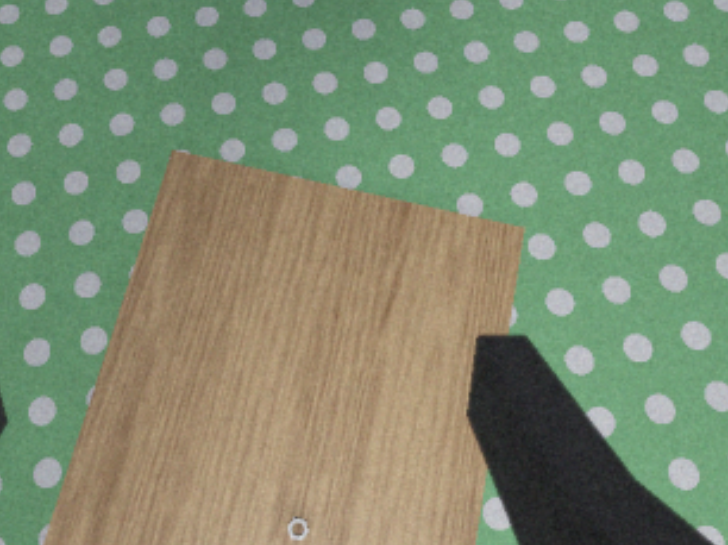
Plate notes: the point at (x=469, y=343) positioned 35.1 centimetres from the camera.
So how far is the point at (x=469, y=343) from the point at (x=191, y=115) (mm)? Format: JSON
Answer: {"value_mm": 218}
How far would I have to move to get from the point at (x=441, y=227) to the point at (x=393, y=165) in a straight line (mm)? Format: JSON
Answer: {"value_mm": 48}
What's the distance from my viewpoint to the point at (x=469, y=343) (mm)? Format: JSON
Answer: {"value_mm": 351}
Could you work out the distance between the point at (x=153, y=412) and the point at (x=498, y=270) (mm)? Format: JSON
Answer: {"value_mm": 210}
